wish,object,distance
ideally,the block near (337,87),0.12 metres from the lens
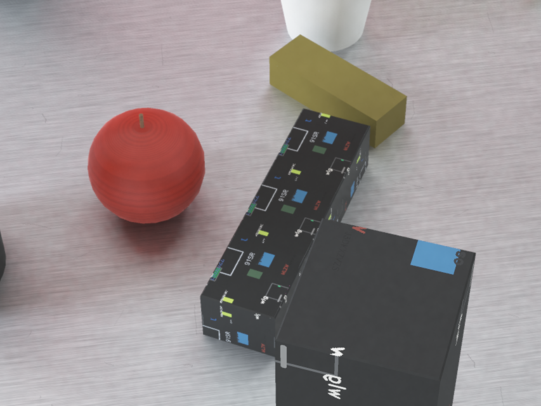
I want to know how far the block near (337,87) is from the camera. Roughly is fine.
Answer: 0.92 metres.
